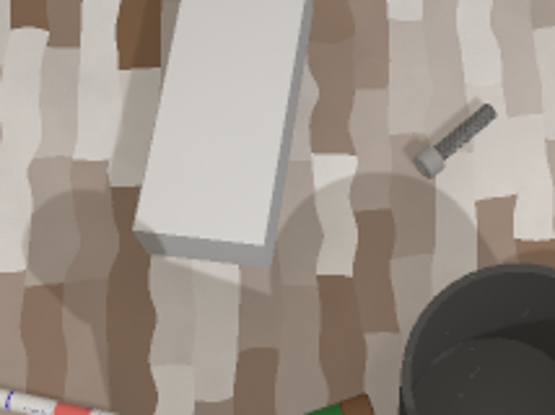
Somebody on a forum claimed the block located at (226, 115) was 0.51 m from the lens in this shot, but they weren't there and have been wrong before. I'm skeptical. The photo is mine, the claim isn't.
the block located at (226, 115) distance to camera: 0.423 m
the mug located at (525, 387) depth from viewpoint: 0.391 m
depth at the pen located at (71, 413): 0.402 m
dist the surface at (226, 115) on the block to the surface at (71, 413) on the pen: 0.133 m
